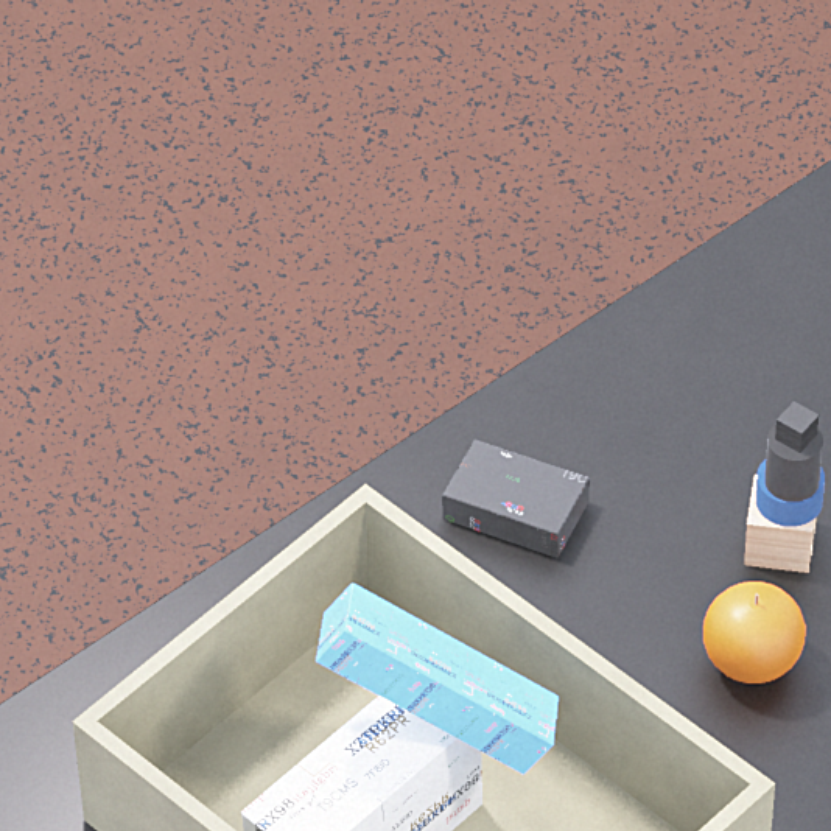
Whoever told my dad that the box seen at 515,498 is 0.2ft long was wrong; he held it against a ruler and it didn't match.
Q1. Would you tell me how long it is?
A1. 0.3ft

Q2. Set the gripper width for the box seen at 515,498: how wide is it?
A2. 0.2ft

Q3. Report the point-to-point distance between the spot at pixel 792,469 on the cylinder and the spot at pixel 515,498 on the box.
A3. 0.7ft

